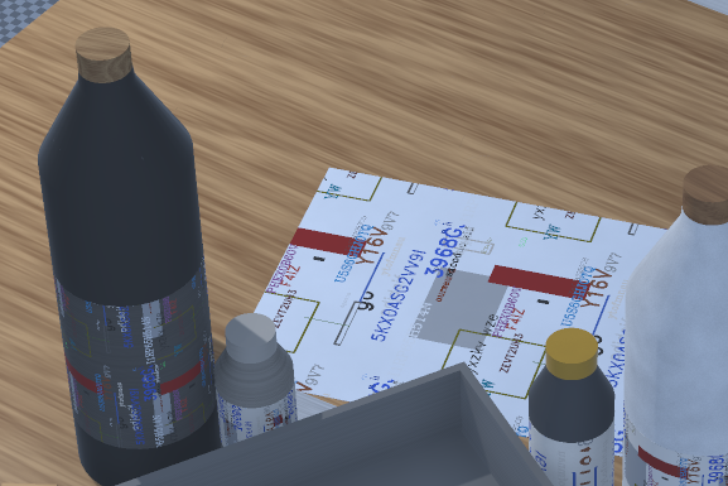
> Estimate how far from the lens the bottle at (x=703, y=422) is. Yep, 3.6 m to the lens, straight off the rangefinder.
3.6 m.
